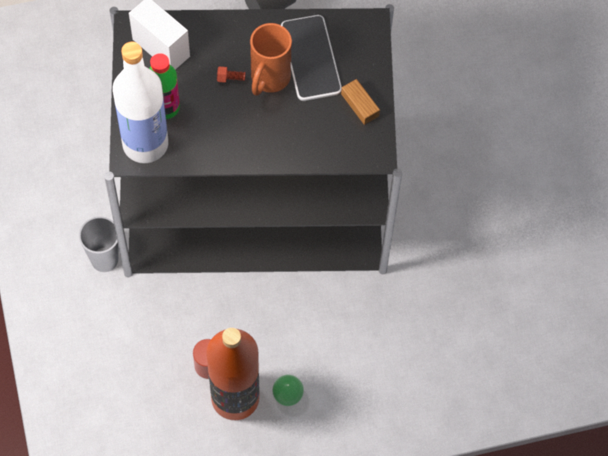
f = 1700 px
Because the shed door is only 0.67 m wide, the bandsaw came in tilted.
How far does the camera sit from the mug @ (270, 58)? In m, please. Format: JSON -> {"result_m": 2.77}
